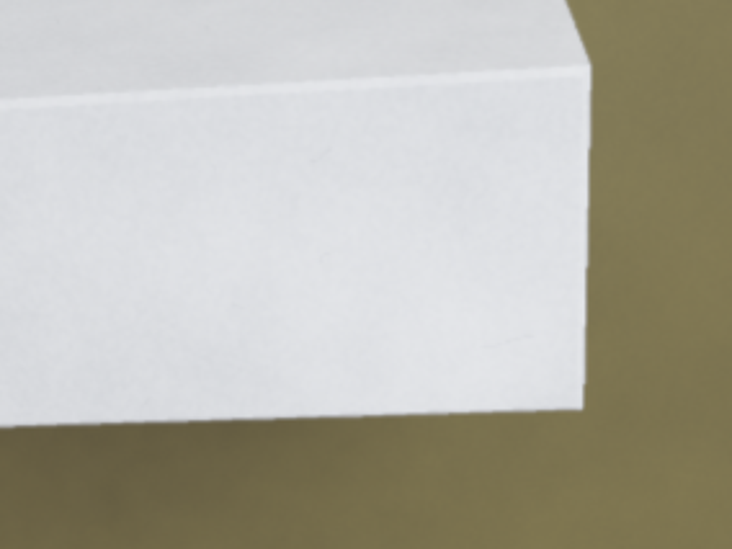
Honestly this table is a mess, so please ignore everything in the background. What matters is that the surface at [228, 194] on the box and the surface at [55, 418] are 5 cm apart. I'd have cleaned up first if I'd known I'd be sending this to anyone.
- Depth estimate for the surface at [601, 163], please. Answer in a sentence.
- Along the camera's viewing axis, the surface at [601, 163] is 27 cm out.
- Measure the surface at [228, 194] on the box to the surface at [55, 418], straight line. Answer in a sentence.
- Between the surface at [228, 194] on the box and the surface at [55, 418], the distance is 5 cm.
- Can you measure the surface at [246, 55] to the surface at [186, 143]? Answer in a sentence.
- As the crow flies, the surface at [246, 55] to the surface at [186, 143] is 2 cm.
